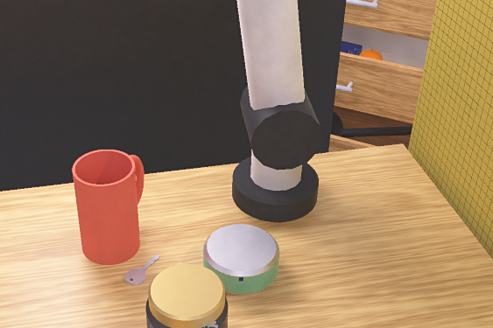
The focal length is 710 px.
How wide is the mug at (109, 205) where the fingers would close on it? 68 mm.
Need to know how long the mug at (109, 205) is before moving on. 131 mm.
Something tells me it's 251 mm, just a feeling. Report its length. 131 mm.
